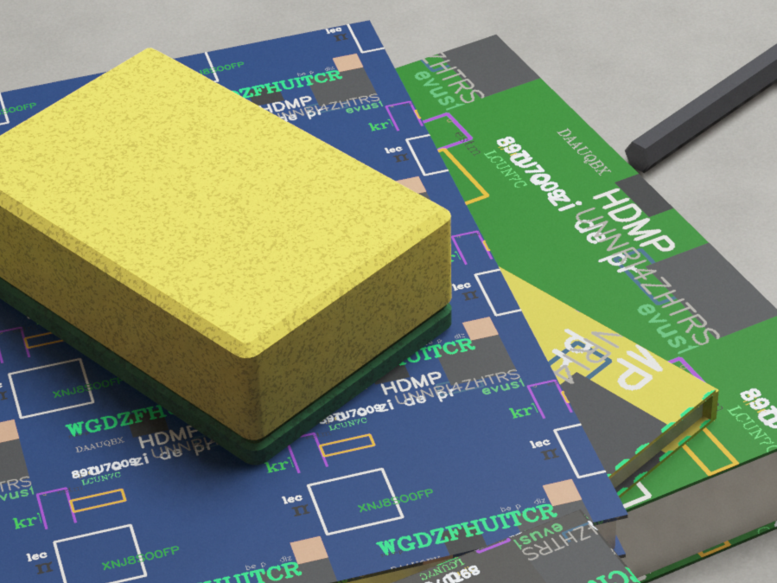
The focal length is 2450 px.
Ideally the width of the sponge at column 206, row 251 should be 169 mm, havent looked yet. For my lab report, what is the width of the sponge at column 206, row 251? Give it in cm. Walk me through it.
Distance ≈ 51.7 cm
Edges: (115, 375), (285, 120)
Apparent size = sqrt((285 - 115)^2 + (375 - 120)^2) = 306 px
Physical size = distance * apparent size / focal length = 51.7 * 306 / 2450 = 6.5 cm
